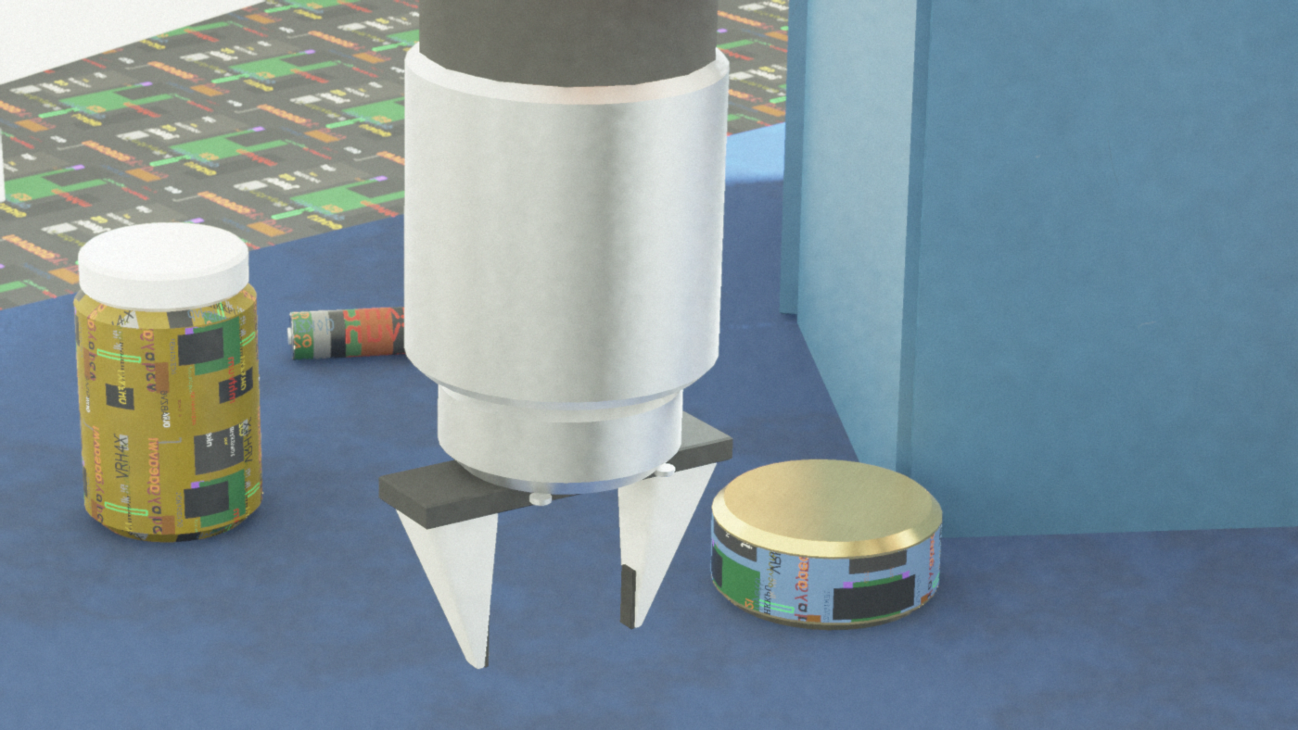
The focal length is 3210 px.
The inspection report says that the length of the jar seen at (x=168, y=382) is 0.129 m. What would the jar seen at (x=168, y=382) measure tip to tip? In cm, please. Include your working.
True size ≈ 12.9 cm, as given
Answer: 12.9 cm
